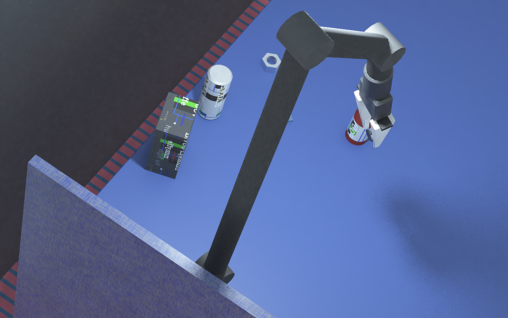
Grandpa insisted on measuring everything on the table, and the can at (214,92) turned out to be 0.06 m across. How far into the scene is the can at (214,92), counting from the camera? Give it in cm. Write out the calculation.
True size ≈ 6.0 cm (your figure)
Endpoints: (202, 88), (226, 96)
Size in the image = √((226 − 202)² + (96 − 88)²) = 25 px
Focal length ≈ 1130 px
Distance = focal length × true size ÷ size in the image = 1130 × 6.0 ÷ 25 = 271.2 cm
